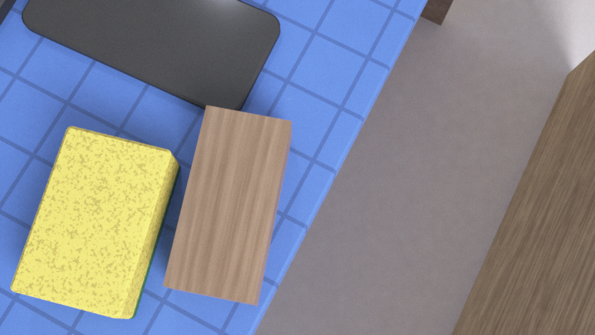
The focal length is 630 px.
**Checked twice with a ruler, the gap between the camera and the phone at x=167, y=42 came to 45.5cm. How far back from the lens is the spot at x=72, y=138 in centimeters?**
40.5cm

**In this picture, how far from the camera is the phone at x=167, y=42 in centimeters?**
45.5cm

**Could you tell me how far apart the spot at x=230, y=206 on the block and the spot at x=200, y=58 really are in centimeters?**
12.1cm

